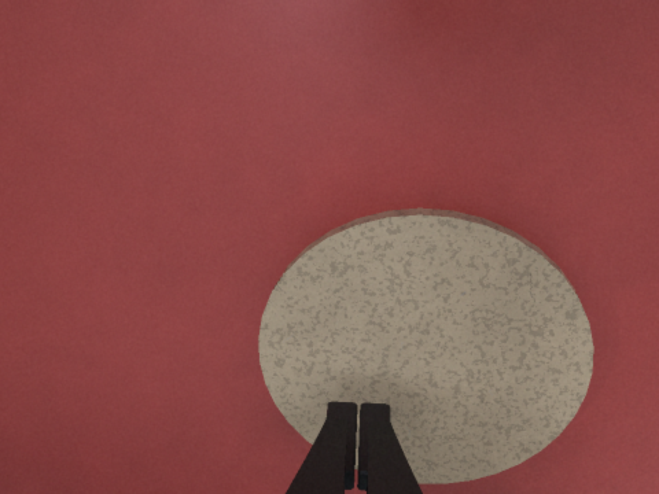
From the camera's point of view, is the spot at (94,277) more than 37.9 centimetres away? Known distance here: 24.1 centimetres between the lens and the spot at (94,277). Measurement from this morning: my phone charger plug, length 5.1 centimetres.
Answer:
no
